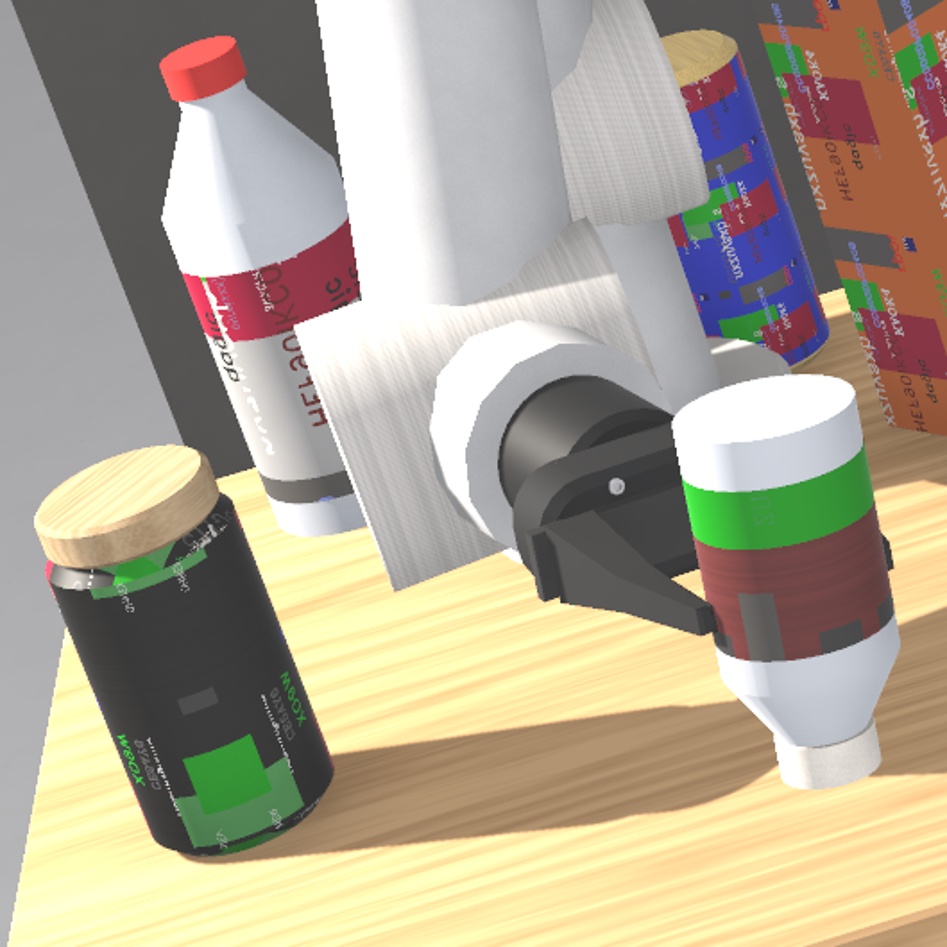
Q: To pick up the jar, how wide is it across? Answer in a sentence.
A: Width-wise, the jar comes in at 0.06 m.
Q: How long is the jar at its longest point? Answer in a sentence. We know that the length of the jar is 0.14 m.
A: The overall length of the jar works out to 0.14 m.
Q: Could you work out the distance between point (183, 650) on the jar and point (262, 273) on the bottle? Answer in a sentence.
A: The segment joining point (183, 650) on the jar and point (262, 273) on the bottle has a length of 0.25 m.
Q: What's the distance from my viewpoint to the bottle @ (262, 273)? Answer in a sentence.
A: Measured from the camera, the bottle @ (262, 273) is 1.78 m away.
